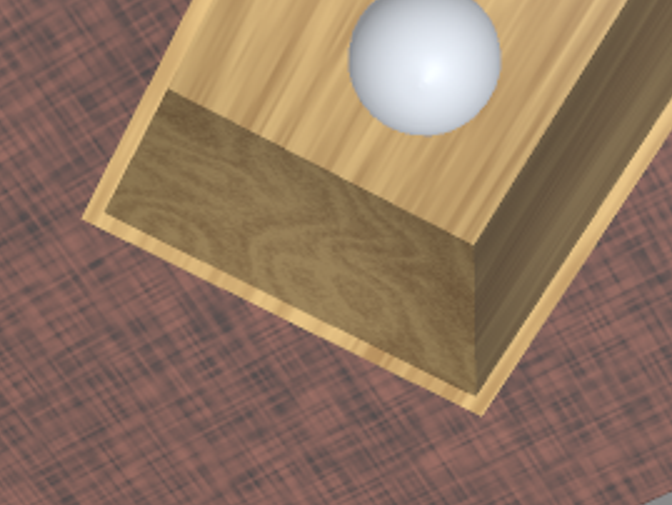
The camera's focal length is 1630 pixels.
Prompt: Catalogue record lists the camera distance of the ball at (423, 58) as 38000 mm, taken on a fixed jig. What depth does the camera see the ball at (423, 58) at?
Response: About 404 mm, going by the photo. Is 38000 mm a typo?

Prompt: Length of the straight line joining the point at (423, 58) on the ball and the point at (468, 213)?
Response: 72 mm.

